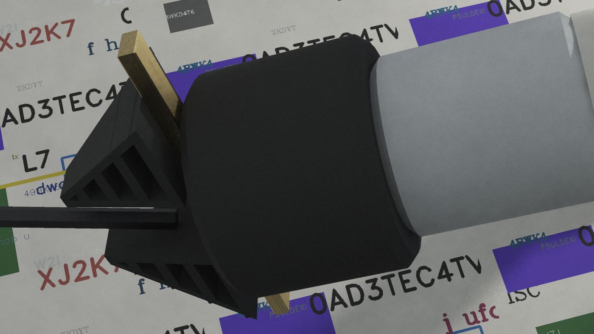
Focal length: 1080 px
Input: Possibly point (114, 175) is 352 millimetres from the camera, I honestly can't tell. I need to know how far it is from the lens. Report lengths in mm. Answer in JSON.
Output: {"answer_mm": 348}
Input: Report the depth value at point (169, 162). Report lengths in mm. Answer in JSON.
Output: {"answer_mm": 336}
